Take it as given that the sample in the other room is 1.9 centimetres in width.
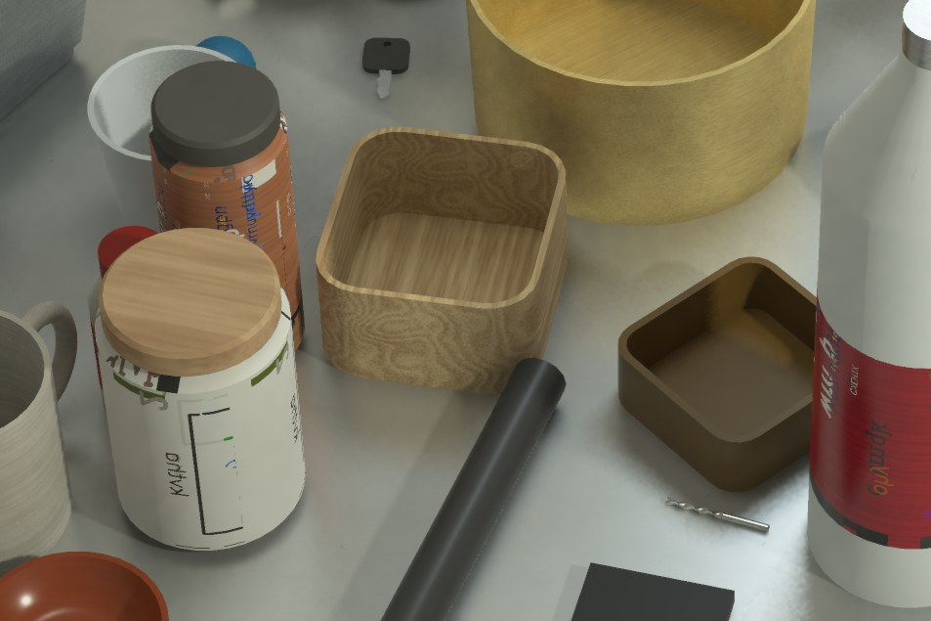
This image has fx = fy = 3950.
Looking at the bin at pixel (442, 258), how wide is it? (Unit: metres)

0.12 metres

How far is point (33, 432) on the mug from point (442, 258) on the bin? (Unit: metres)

0.25 metres

